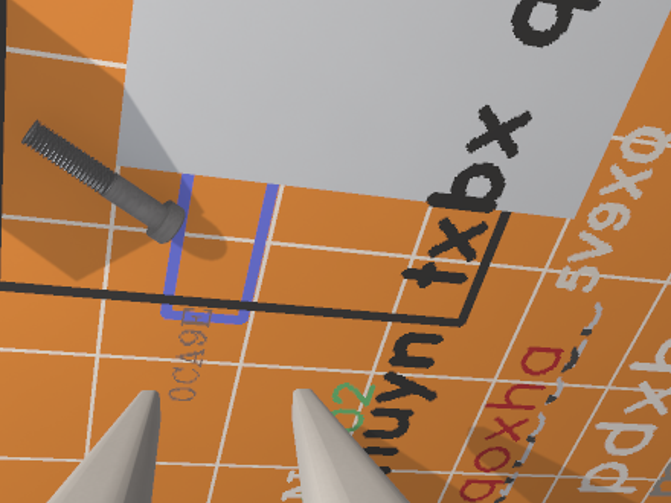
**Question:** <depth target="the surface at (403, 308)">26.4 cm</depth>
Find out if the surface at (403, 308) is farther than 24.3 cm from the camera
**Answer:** Yes.

